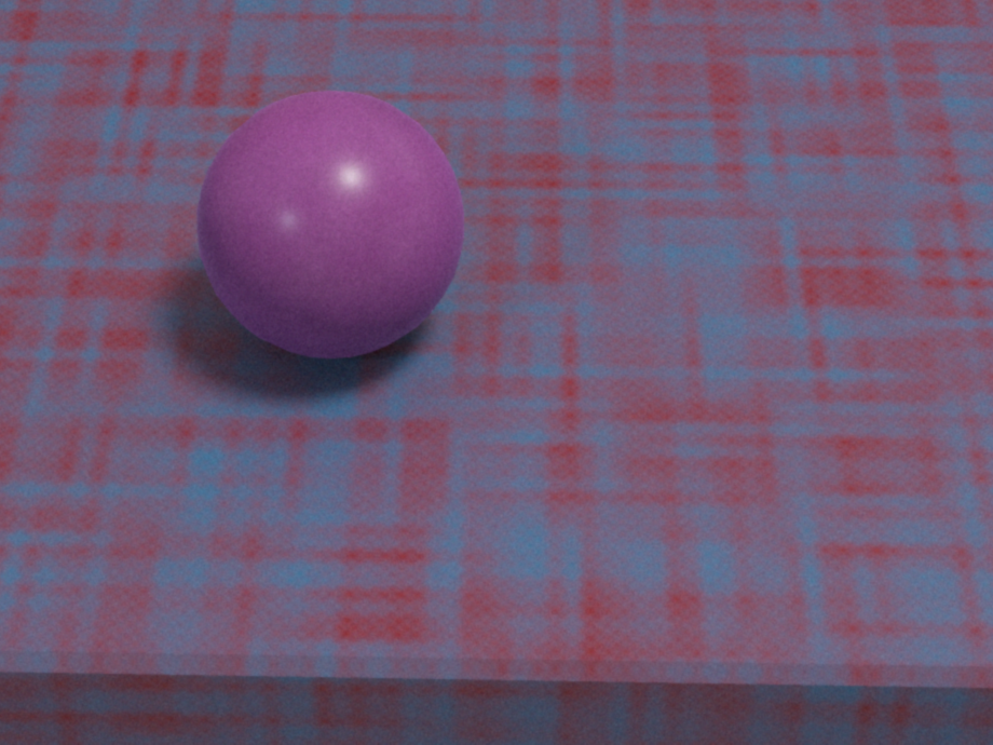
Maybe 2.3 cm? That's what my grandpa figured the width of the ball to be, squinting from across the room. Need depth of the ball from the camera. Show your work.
Actual size ≈ 3.9 cm
Edges: (196, 224), (463, 224)
Apparent size = 463 − 196 = 267 px
Focal length ≈ 2370 px
Depth = focal length × actual size / apparent size = 2370 × 3.9 / 267 = 34.6 cm
